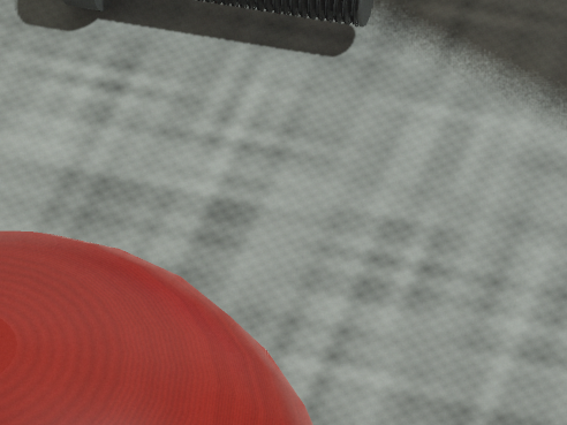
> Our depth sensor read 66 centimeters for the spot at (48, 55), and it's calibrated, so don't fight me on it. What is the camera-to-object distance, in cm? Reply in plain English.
66 centimeters from the camera.
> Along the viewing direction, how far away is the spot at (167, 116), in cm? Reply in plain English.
That's 64.6 centimeters.
